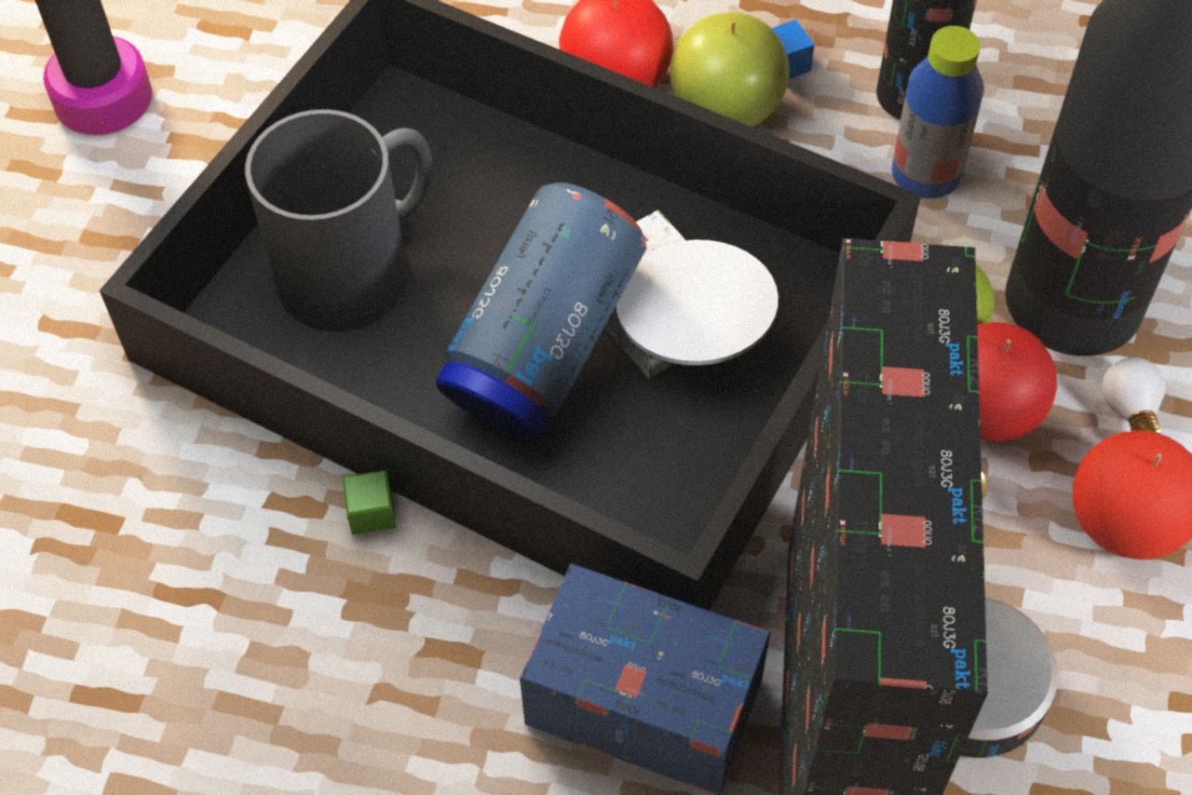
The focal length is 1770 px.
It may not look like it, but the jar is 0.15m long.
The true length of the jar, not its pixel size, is 0.15m.
